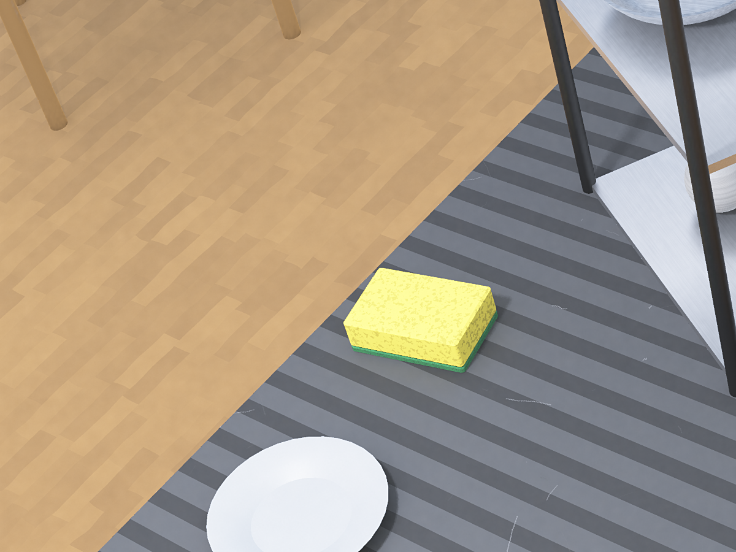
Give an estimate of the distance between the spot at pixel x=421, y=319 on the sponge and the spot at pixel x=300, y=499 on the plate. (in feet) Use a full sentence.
Going straight from the spot at pixel x=421, y=319 on the sponge to the spot at pixel x=300, y=499 on the plate covers 0.6 ft.
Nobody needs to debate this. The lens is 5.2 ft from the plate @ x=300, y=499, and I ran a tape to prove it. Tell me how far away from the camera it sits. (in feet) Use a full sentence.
The camera is separated from the plate @ x=300, y=499 by 5.2 ft.
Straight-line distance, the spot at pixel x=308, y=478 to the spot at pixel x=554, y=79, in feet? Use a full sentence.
The 3D distance between the spot at pixel x=308, y=478 and the spot at pixel x=554, y=79 comes to 4.6 ft.
